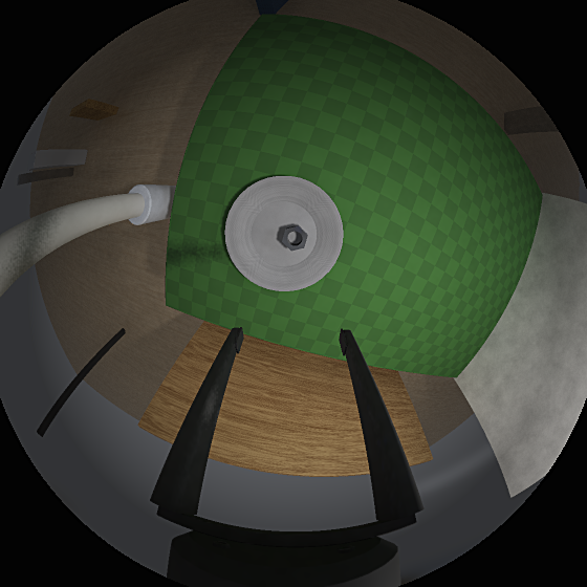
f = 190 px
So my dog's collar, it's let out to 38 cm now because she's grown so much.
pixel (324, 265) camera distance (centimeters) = 33.7
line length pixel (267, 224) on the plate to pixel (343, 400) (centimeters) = 66.9
